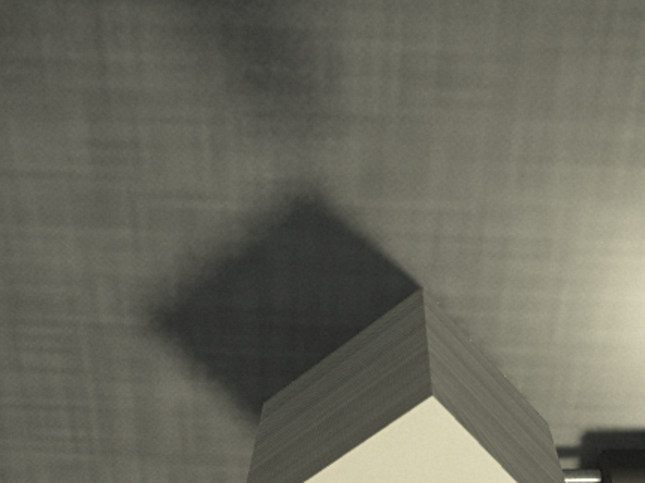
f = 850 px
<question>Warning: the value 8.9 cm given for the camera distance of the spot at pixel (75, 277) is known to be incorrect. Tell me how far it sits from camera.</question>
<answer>It's roughly 23.7 cm from the lens.</answer>
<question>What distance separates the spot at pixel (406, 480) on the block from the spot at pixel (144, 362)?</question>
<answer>They're about 9.1 cm apart.</answer>
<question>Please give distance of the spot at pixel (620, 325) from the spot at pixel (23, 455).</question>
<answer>My estimate is 18.3 cm.</answer>
